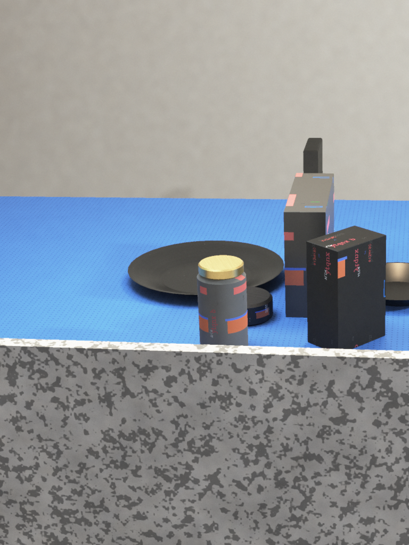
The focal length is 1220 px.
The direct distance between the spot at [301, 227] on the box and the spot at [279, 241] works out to 0.4 meters.
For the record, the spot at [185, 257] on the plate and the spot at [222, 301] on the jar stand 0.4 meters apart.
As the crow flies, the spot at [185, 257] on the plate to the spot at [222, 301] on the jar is 0.4 meters.
